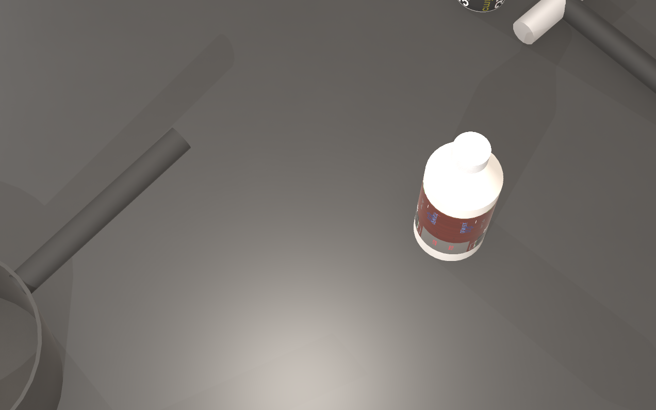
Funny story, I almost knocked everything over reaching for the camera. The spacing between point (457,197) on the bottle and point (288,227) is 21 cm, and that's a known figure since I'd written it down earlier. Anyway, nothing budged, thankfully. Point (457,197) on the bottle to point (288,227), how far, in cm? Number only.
21
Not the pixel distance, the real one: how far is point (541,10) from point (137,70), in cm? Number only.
46.3
